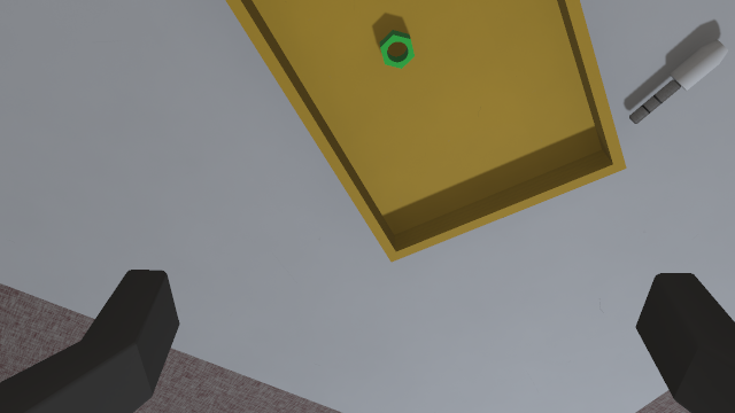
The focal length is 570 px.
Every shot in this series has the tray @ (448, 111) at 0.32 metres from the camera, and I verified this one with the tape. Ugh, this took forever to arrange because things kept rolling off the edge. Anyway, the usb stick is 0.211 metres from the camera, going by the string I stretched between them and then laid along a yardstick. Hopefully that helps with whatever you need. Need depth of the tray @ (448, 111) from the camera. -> 0.32 metres
